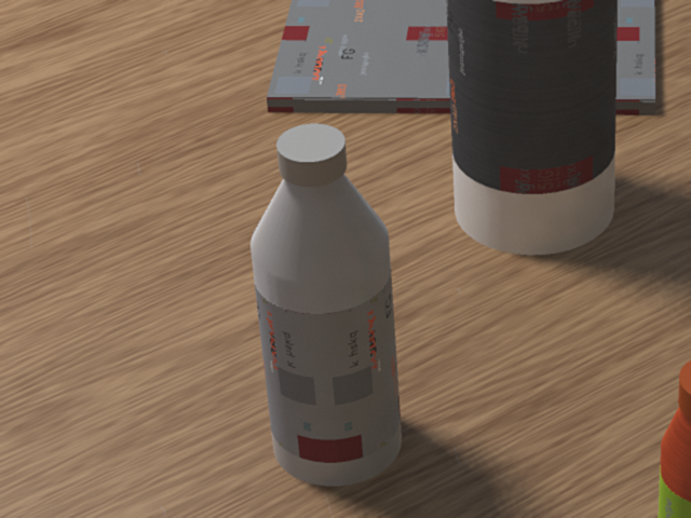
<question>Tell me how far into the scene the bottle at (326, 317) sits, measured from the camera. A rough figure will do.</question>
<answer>The depth is 94 cm.</answer>
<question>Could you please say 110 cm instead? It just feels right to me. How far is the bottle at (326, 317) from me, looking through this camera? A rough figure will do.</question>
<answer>That's 94 cm.</answer>
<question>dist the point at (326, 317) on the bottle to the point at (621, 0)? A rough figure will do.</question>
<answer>They're about 46 cm apart.</answer>
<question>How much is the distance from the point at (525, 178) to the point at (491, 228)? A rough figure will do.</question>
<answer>I'd say 4 cm.</answer>
